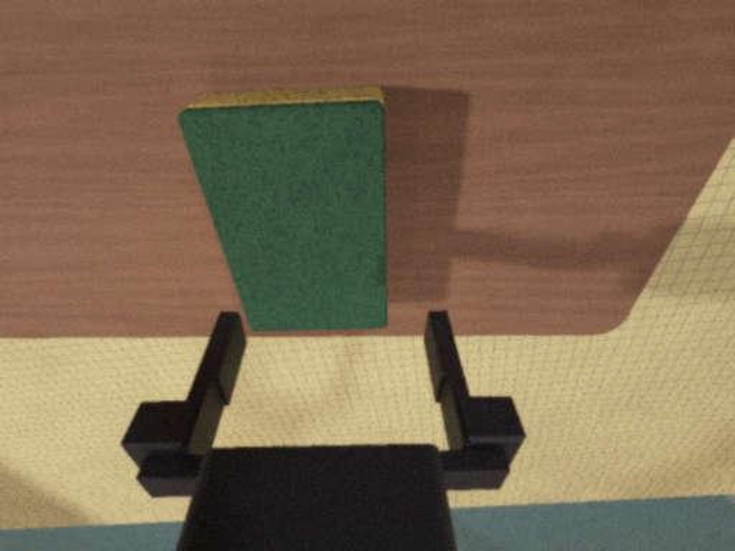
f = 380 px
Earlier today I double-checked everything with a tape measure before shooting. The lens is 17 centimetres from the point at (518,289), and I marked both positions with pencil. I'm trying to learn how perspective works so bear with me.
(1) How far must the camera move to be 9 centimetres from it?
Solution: 8 centimetres
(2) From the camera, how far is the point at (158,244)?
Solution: ~15.6 centimetres
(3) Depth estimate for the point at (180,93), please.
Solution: ~11.9 centimetres
